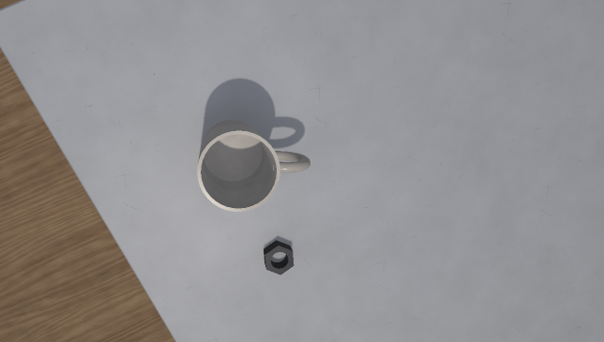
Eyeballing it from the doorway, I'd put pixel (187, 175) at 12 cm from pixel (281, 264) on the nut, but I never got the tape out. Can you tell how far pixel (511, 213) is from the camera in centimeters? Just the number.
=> 53
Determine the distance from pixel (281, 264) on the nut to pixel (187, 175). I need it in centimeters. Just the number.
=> 15
